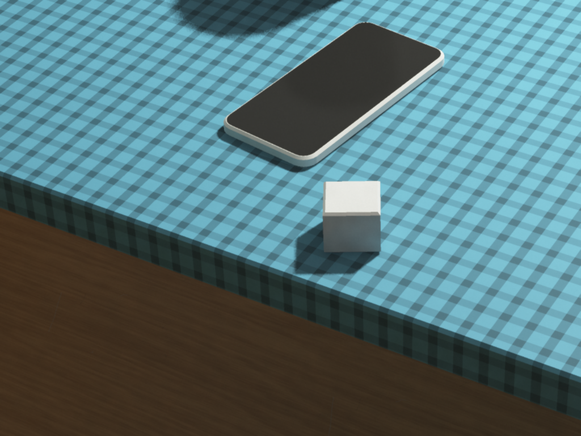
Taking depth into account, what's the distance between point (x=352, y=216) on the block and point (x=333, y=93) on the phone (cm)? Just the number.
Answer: 14.8
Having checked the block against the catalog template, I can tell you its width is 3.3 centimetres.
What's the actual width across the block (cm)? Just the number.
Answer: 3.3
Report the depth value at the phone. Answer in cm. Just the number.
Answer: 115.3
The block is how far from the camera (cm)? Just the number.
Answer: 102
